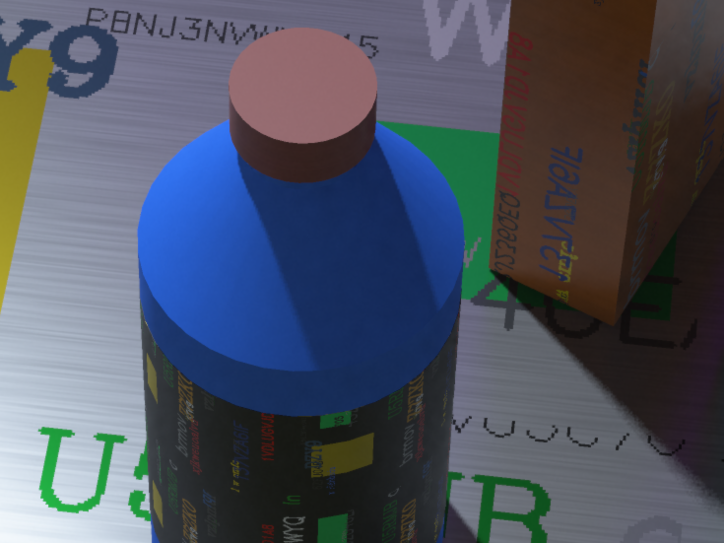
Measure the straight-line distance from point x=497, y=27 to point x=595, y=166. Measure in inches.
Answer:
4.4
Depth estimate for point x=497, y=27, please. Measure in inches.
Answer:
37.8
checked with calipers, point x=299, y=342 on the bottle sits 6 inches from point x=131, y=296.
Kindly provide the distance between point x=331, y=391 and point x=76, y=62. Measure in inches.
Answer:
8
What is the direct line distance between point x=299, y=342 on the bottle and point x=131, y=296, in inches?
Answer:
6
